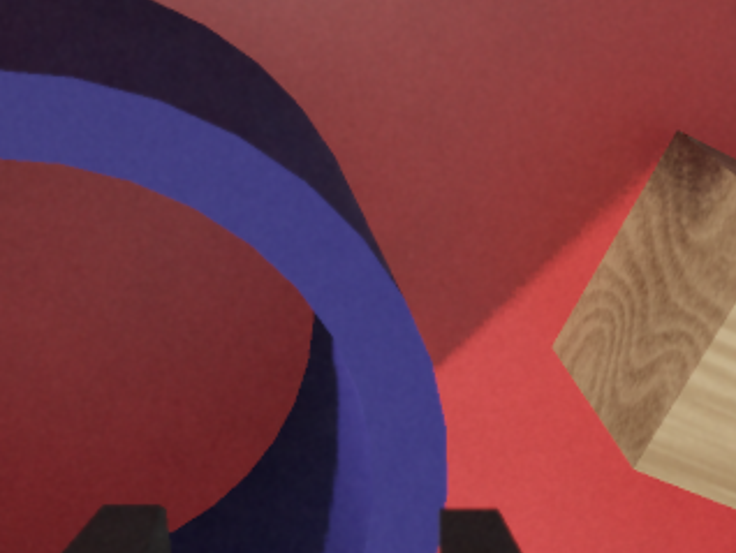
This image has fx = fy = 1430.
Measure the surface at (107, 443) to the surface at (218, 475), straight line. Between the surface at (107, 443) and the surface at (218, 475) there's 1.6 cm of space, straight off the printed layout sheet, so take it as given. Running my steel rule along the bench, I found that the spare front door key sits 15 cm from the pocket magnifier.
1.6 cm
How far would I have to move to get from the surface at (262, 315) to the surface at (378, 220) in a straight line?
about 2 cm
